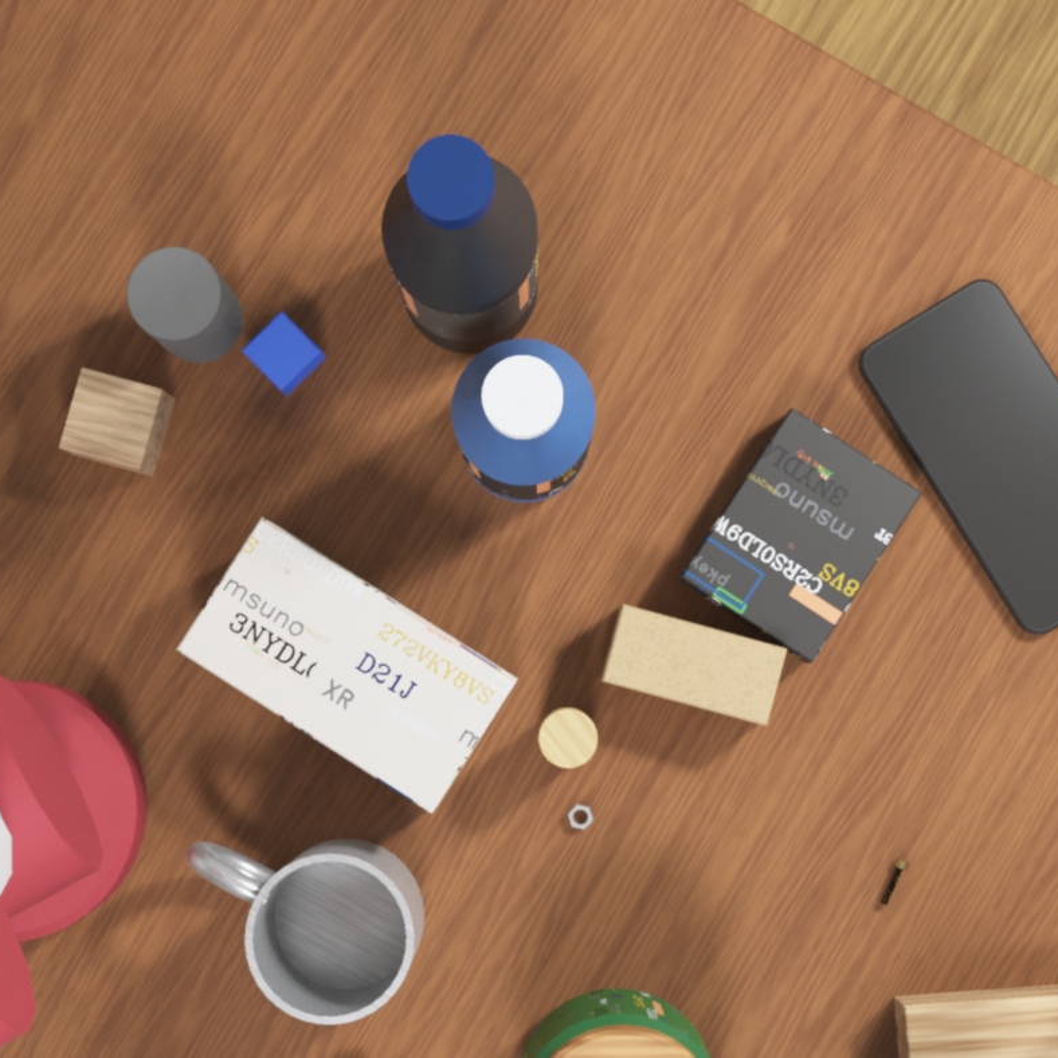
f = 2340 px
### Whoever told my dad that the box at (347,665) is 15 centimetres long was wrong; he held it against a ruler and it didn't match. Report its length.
12.3 centimetres.

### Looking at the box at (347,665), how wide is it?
6.3 centimetres.

